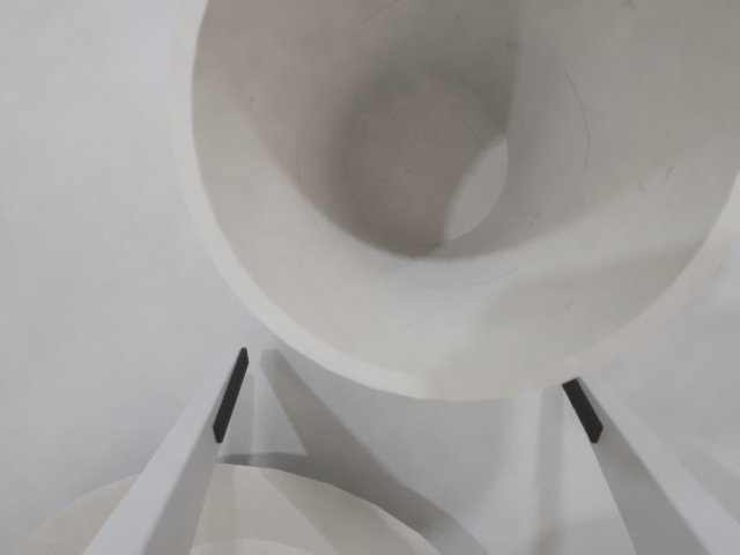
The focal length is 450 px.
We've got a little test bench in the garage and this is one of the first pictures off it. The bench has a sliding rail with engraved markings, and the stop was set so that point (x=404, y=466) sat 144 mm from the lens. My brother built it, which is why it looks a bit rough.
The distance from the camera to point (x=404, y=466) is 144 mm.
